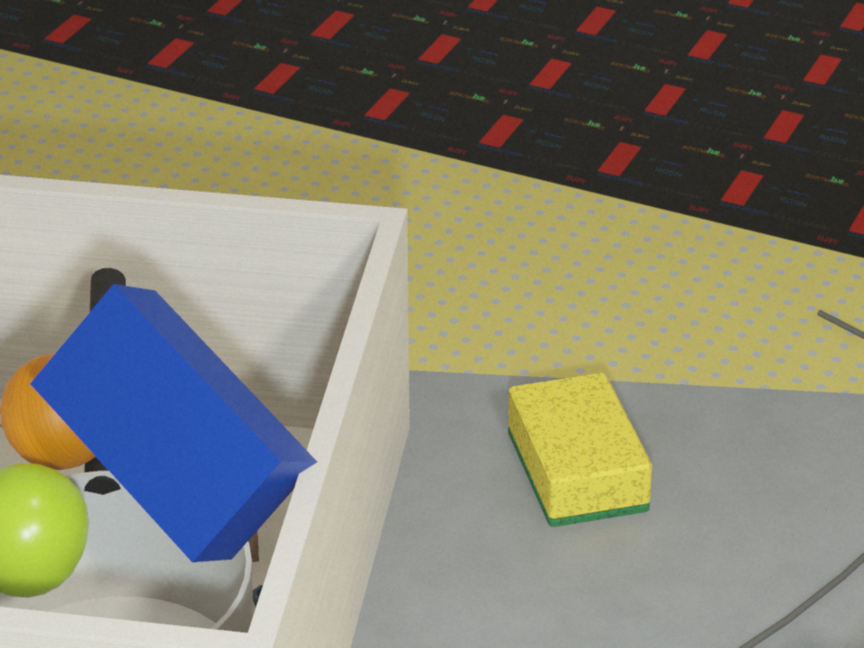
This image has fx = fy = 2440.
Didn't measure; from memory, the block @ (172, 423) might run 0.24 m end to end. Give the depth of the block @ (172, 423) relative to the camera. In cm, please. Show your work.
Physical size ≈ 14.3 cm
Edge pixels: (79, 326), (264, 521)
Size in the image = √((264 − 79)² + (521 − 326)²) = 269 px
Depth = focal length × physical size / size in the image = 2440 × 14.3 / 269 = 129.7 cm
